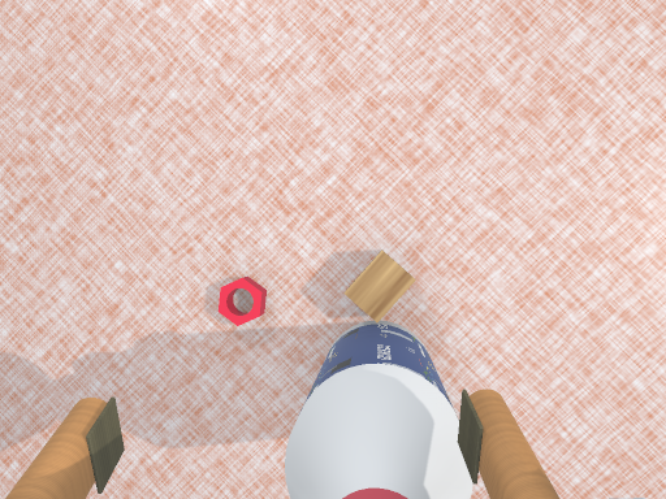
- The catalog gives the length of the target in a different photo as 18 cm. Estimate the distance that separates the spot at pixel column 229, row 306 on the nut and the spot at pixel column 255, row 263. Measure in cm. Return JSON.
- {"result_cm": 3.1}
